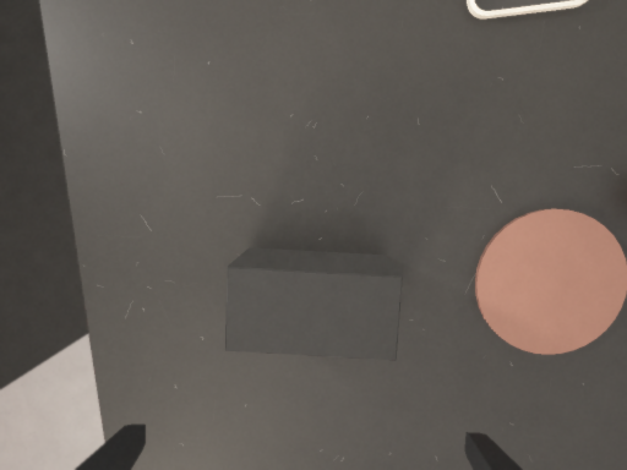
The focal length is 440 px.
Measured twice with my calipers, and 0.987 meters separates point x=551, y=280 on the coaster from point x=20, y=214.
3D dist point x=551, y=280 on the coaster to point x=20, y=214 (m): 0.987
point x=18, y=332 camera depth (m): 0.885
